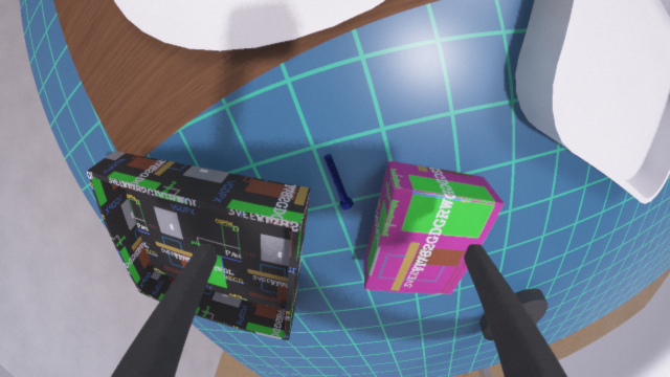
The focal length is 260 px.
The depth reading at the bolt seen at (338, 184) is 0.161 metres.
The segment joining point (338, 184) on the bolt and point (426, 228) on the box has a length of 0.06 metres.
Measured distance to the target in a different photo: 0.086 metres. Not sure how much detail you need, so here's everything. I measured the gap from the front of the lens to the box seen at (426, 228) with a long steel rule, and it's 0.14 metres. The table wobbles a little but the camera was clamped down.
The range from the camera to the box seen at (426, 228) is 0.14 metres.
